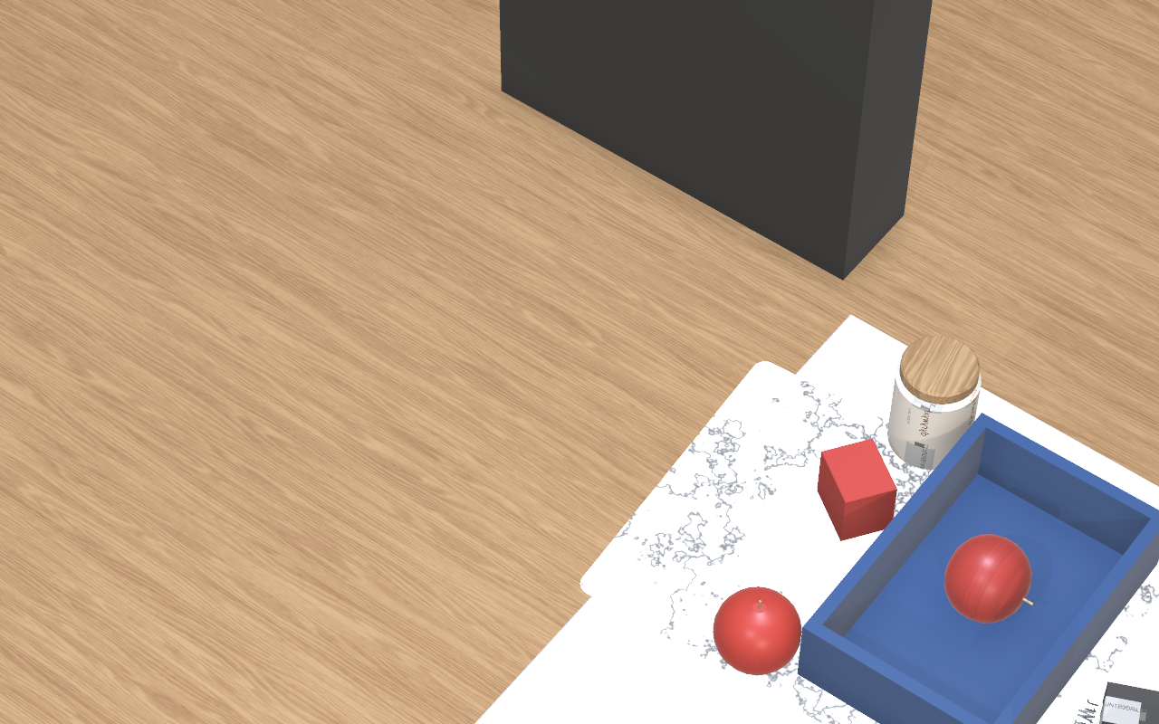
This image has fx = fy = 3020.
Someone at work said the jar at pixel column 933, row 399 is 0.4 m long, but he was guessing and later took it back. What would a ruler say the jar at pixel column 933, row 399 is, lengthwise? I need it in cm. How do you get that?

Depth ≈ 282.8 cm
Opposite edges: (923, 468), (945, 336)
Span in pixels = √((945 − 923)² + (468 − 336)²) = 134 px
Real span = depth × span in pixels / focal length = 282.8 × 134 / 3020 = 12.5 cm
